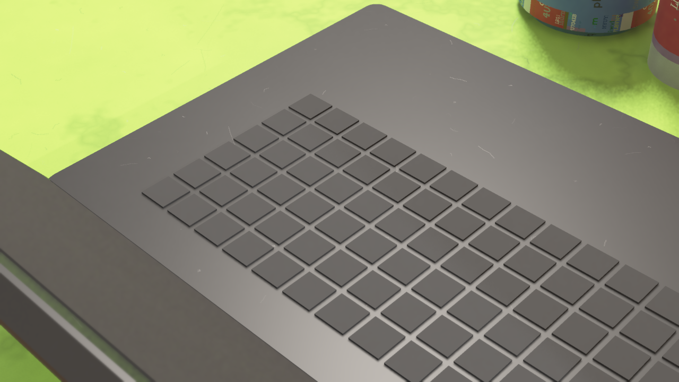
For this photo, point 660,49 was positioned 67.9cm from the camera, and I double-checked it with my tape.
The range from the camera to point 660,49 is 67.9cm.
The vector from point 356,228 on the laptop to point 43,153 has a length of 21.3cm.
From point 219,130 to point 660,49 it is 29.6cm.
